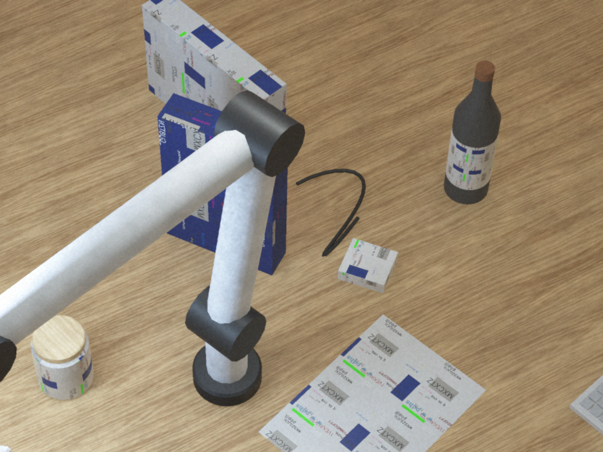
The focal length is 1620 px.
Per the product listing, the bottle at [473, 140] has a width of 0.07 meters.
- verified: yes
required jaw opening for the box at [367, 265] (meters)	0.08
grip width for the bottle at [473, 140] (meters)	0.07
